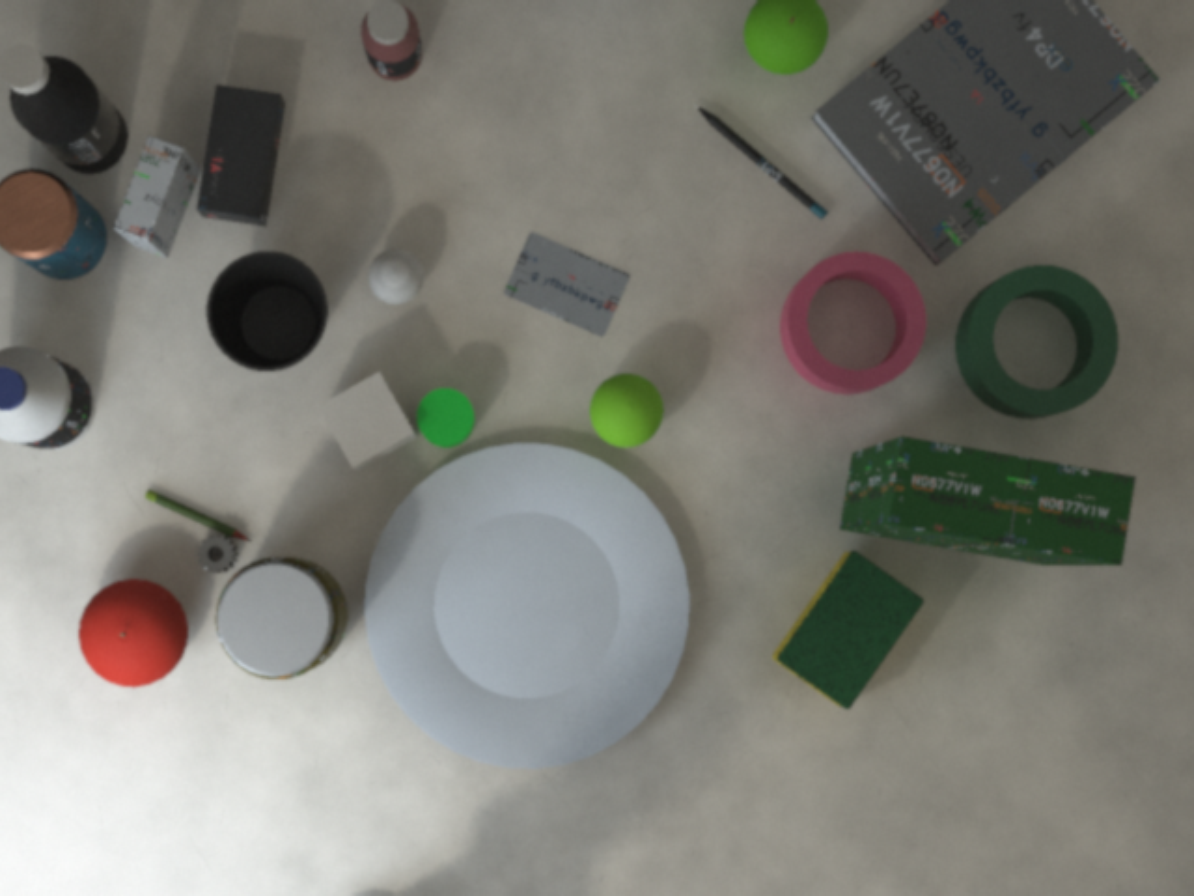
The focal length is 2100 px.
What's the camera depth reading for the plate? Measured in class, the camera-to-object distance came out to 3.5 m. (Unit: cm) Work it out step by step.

Depth = 350.0 cm (from the question)
No estimate is needed, so the answer is 350.0 cm.
